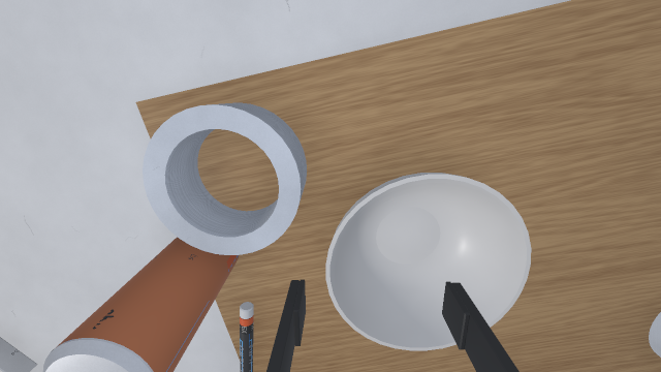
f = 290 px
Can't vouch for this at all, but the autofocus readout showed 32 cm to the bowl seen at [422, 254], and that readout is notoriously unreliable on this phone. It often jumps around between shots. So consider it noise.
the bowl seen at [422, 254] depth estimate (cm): 26
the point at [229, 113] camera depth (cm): 18
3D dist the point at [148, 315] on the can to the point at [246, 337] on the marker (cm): 15
